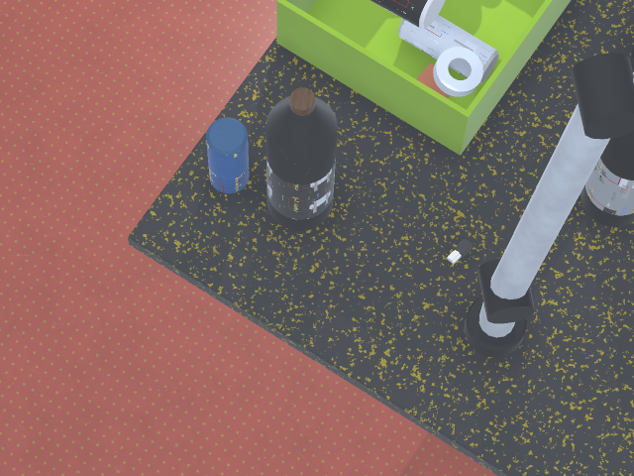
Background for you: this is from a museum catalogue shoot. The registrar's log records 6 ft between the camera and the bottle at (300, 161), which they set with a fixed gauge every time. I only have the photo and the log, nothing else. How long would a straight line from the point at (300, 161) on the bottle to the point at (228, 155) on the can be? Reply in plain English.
The segment joining the point at (300, 161) on the bottle and the point at (228, 155) on the can has a length of 0.4 ft.
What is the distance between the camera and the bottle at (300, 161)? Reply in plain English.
The distance between the lens and the bottle at (300, 161) is 6 ft.
